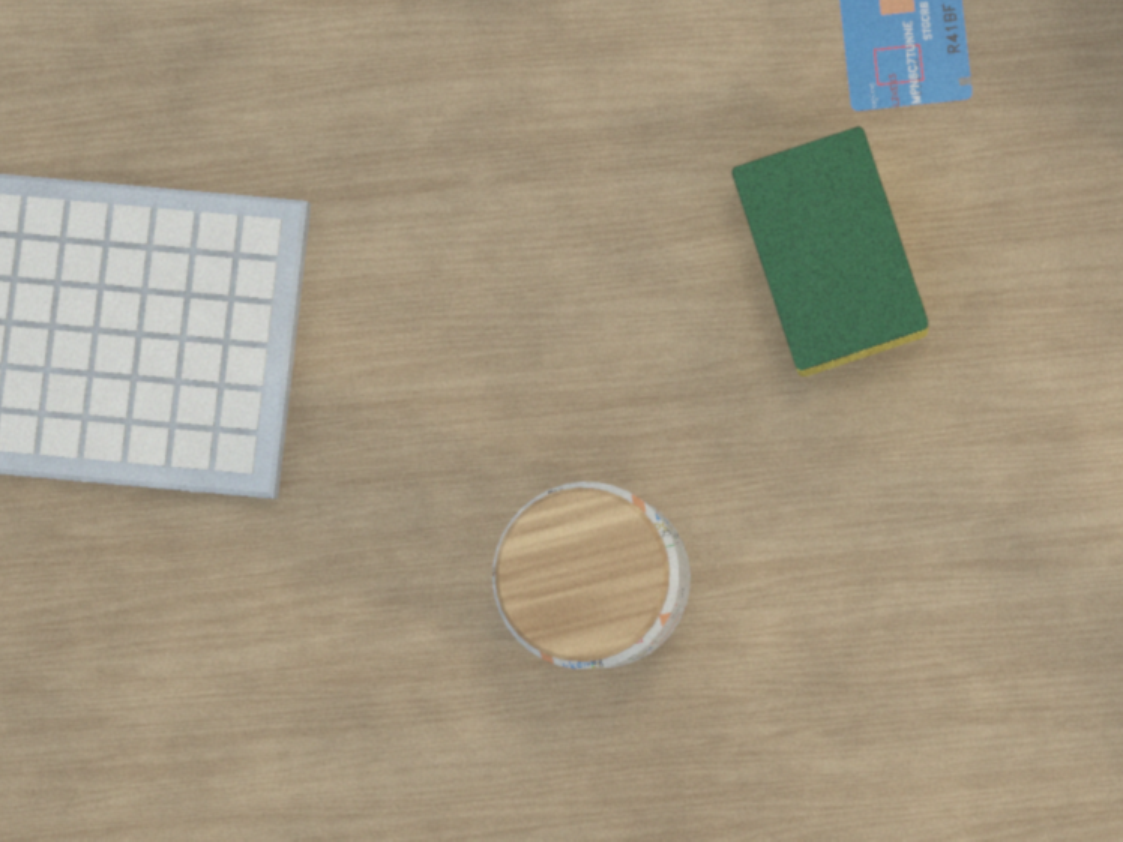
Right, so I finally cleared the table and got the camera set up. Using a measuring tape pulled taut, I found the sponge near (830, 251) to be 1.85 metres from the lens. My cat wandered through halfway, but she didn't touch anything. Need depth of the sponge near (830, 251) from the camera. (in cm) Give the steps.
Distance from the camera ≈ 185.0 cm (given)
So the depth is 185.0 cm.
